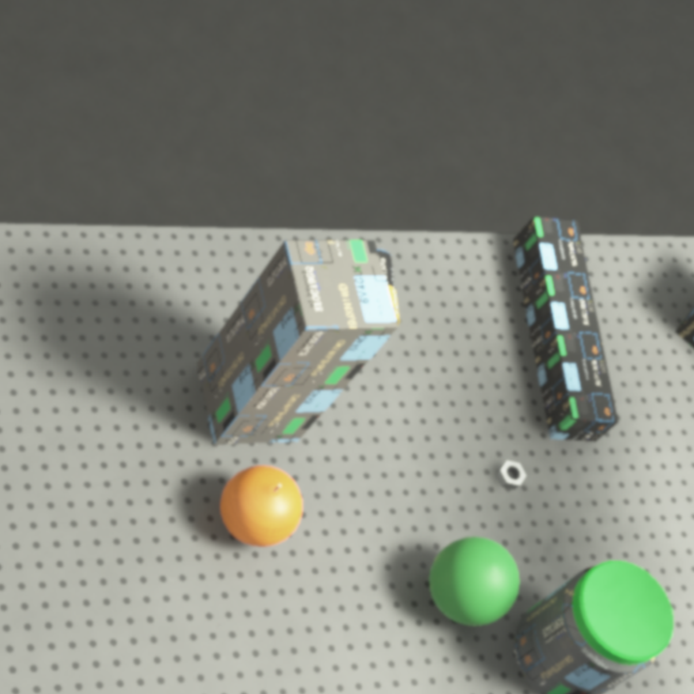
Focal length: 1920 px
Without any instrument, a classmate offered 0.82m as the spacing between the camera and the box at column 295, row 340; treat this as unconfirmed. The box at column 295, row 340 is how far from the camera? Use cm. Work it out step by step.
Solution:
True span ≈ 9.7 cm
Edges: (240, 304), (349, 381)
Apparent span = √((349 - 240)² + (381 - 304)²) = 133 px
Depth = focal length · true span / apparent span = 1920 · 9.7 / 133 = 140.0 cm
